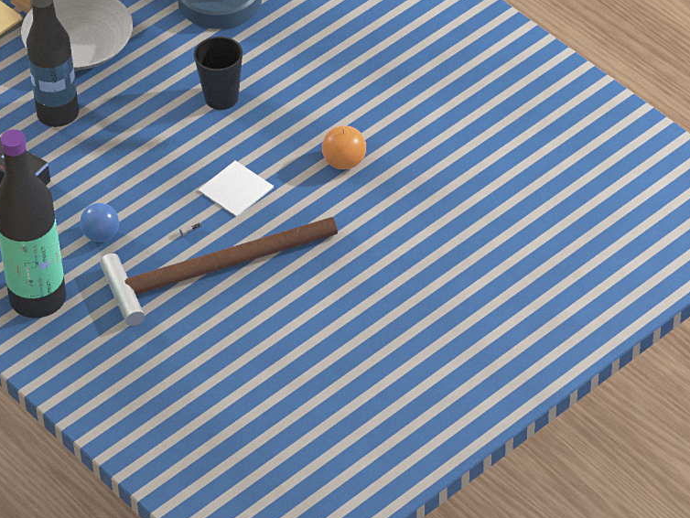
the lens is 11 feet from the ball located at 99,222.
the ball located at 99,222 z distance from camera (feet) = 11
